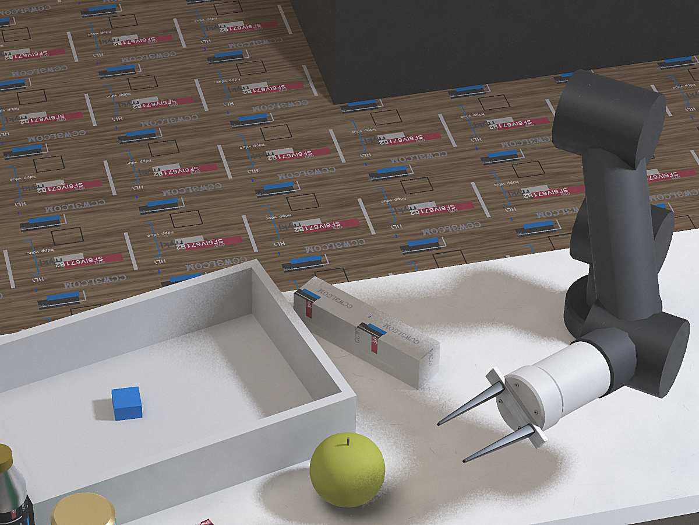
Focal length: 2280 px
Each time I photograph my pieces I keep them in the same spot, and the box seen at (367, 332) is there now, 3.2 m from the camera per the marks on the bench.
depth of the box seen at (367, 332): 3.2 m
